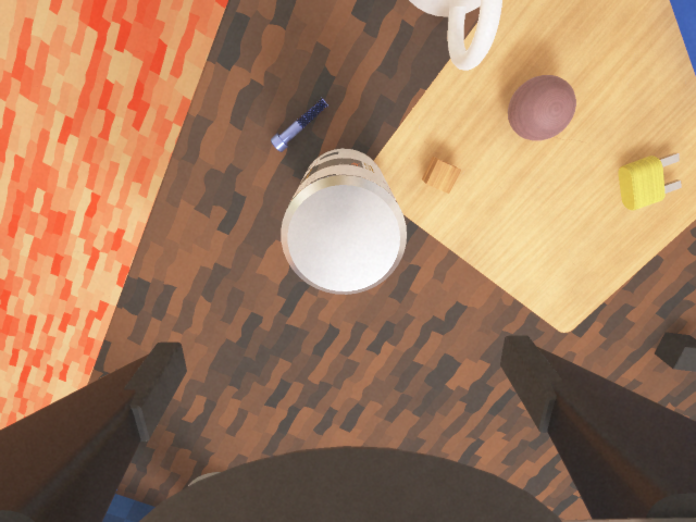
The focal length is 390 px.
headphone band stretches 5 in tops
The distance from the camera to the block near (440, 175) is 11.5 in.
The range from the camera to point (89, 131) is 36.9 in.
